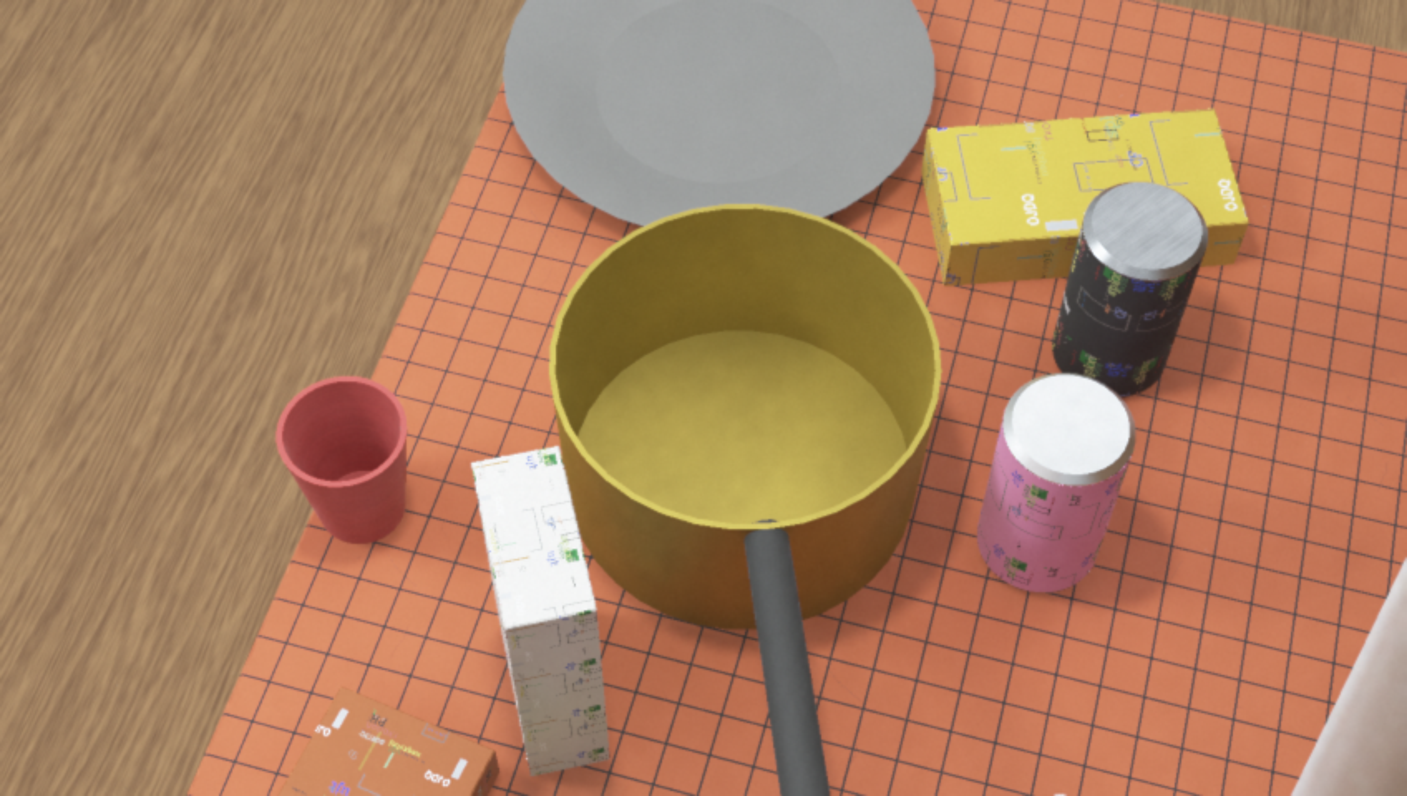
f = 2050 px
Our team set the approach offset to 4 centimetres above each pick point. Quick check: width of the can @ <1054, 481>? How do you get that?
Depth ≈ 103.1 cm
Edges: (993, 462), (1114, 503)
Size in pixels = √((1114 - 993)² + (503 - 462)²) = 128 px
True size = depth · size in pixels / focal length = 103.1 · 128 / 2050 = 6.4 cm
